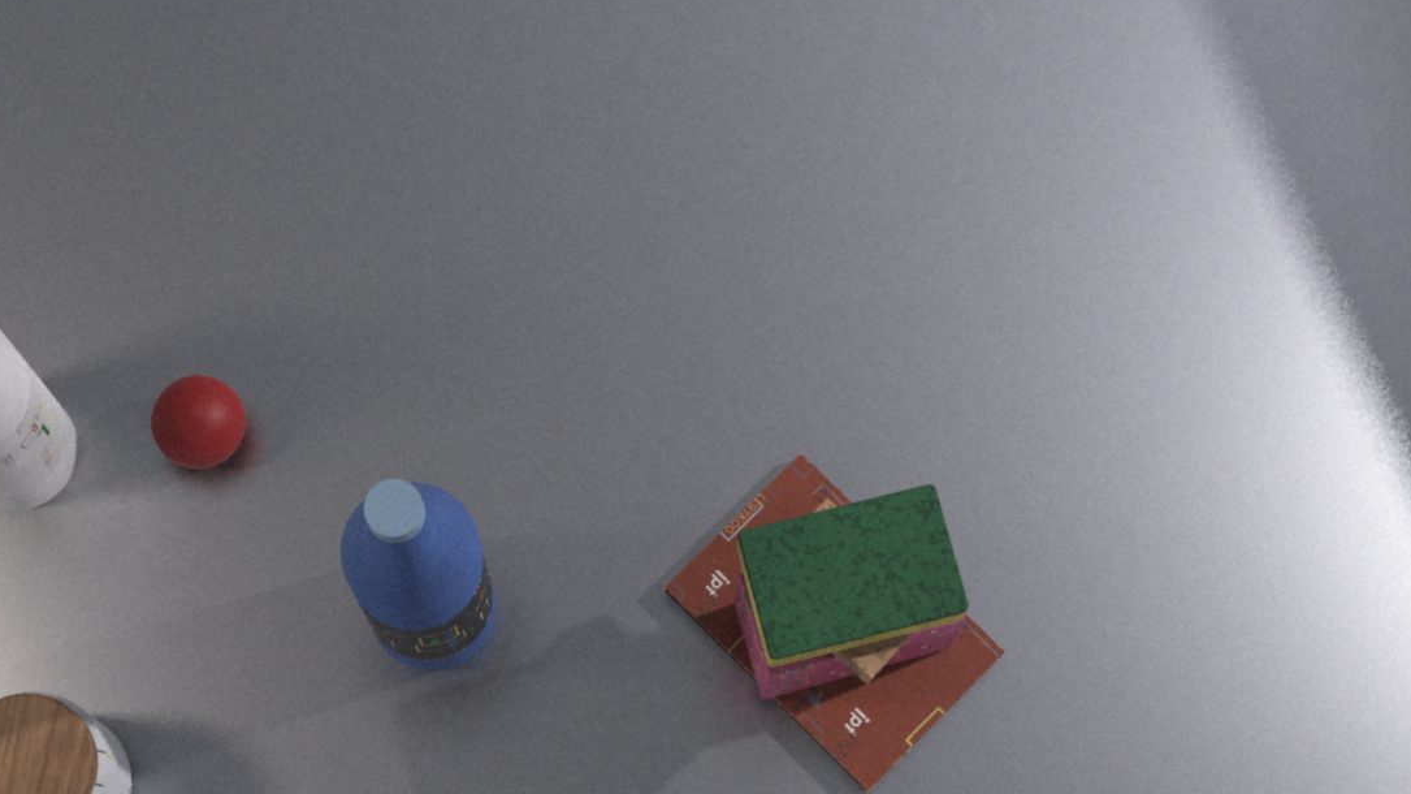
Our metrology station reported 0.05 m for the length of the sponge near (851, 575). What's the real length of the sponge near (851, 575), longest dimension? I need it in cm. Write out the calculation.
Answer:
Real span ~ 5.0 cm (as stated)
Answer: 5.0 cm
